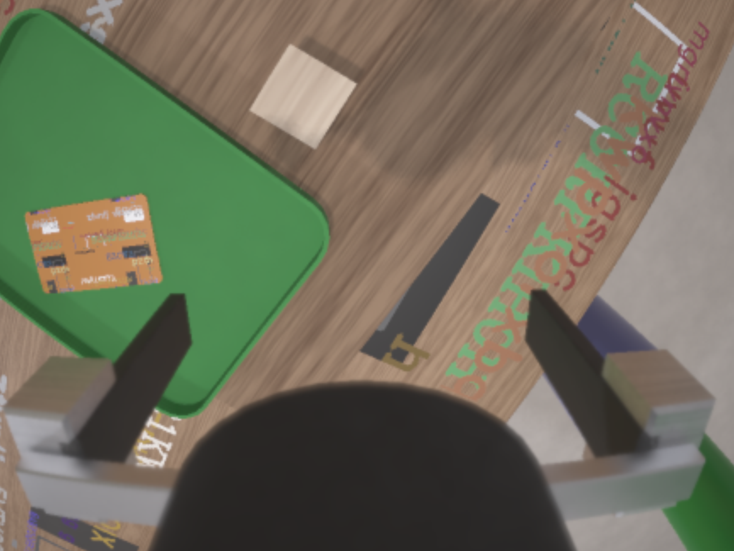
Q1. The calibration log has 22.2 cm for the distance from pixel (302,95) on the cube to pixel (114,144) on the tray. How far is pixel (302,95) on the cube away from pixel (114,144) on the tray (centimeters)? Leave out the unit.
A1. 22.2

